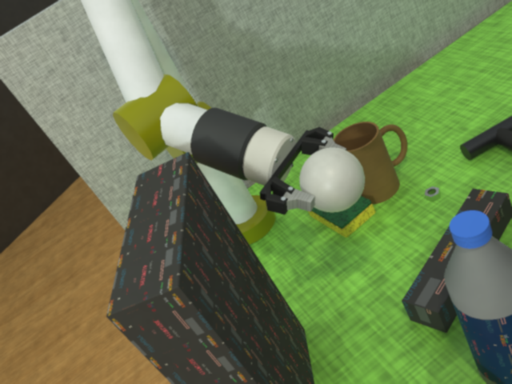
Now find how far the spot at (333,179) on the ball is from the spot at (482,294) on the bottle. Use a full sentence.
Between the spot at (482,294) on the bottle and the spot at (333,179) on the ball, the distance is 167 mm.
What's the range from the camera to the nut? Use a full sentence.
The camera sees the nut at a depth of 745 mm.
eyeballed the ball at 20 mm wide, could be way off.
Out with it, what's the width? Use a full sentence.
The width across the ball works out to 58 mm.
